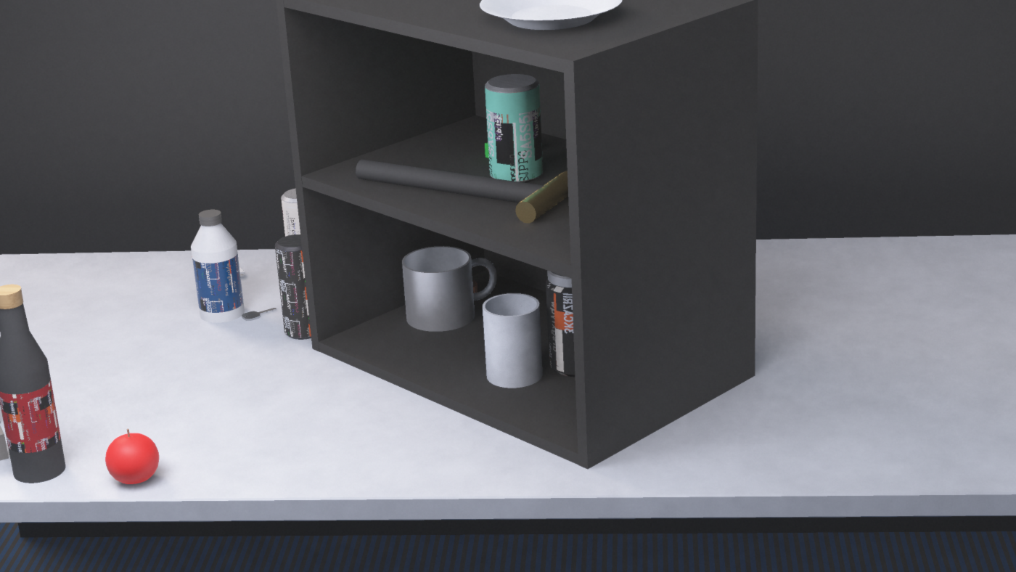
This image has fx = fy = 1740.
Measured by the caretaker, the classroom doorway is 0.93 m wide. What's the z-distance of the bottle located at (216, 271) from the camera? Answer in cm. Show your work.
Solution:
Actual size ≈ 15.8 cm
Endpoints: (209, 209), (223, 322)
Size in pixels = √((223 - 209)² + (322 - 209)²) = 114 px
Distance from the camera = focal length × actual size / size in pixels = 1740 × 15.8 / 114 = 241.2 cm
